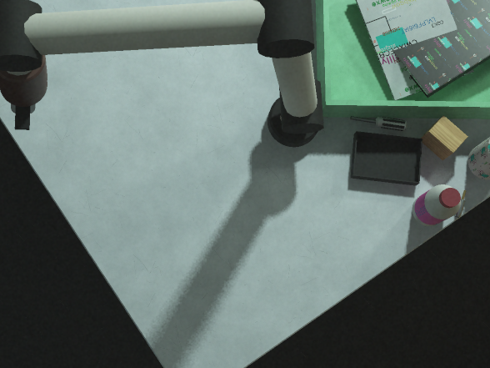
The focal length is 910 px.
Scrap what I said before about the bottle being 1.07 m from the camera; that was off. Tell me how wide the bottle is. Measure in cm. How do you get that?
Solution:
Distance ≈ 144.6 cm
Opposite edges: (429, 190), (444, 220)
Size in the image = sqrt((444 - 429)^2 + (220 - 190)^2) = 34 px
Actual size = distance * size in the image / focal length = 144.6 * 34 / 910 = 5.4 cm
